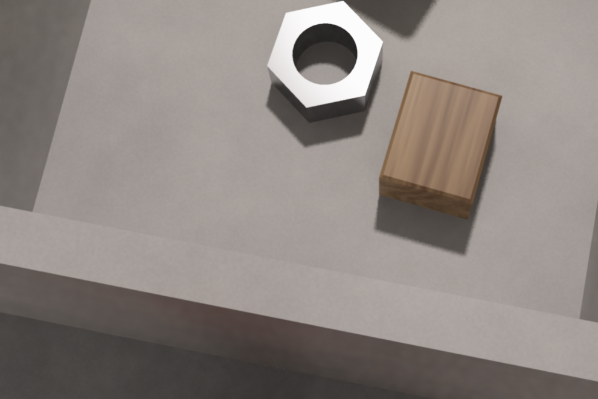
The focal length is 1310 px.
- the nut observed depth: 16.5 inches.
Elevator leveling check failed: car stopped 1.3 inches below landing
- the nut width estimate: 1.4 inches.
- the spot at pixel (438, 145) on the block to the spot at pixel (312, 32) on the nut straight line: 2.3 inches.
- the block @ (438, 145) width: 1.1 inches.
